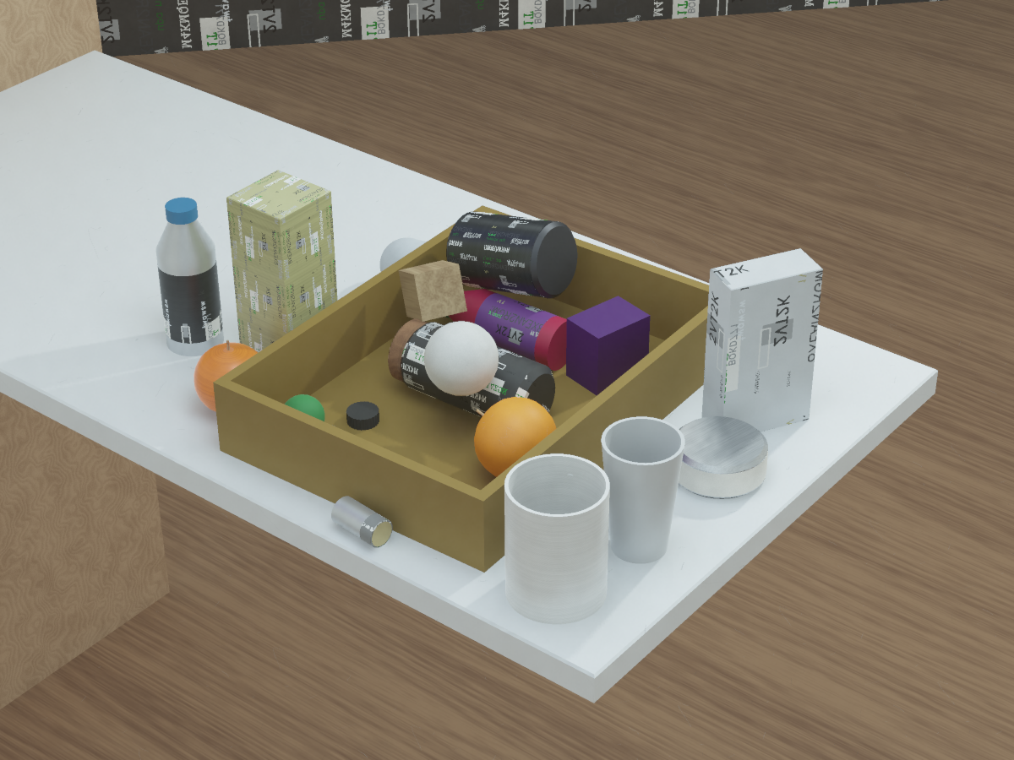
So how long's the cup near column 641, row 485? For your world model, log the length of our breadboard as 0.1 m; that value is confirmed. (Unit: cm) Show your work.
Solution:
Depth ≈ 172.7 cm
Edge pixels: (623, 559), (647, 417)
Size in pixels = √((647 - 623)² + (559 - 417)²) = 144 px
Focal length ≈ 2060 px
Actual size = depth · size in pixels / focal length = 172.7 · 144 / 2060 = 12.1 cm
